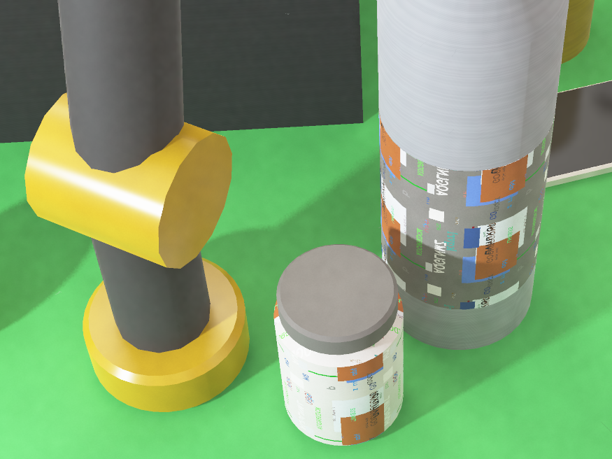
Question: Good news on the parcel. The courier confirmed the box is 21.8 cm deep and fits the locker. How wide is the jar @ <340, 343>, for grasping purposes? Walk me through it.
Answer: Depth ≈ 70.6 cm
Edges: (277, 344), (403, 344)
Size in pixels = 403 − 277 = 126 px
Focal length ≈ 1380 px
Actual size = depth × size in pixels ÷ focal length = 70.6 × 126 ÷ 1380 = 6.4 cm
